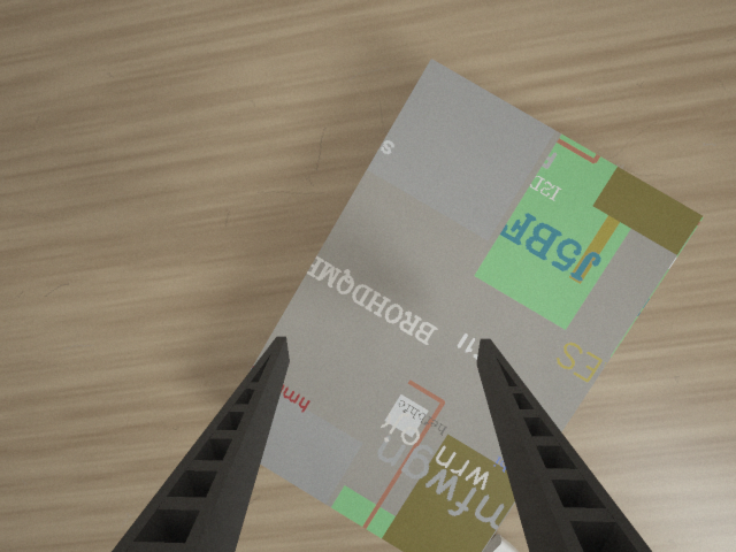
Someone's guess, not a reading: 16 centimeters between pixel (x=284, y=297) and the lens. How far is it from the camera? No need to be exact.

18 centimeters

